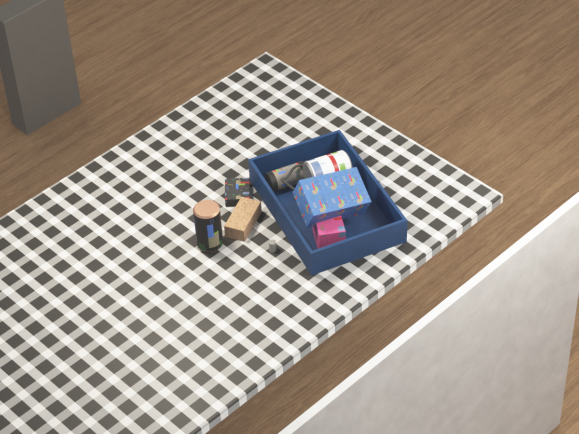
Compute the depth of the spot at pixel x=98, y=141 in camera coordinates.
5.08 metres
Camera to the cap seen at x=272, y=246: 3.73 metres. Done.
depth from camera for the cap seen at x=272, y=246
3.73 metres
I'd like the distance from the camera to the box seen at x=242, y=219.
3.78 metres
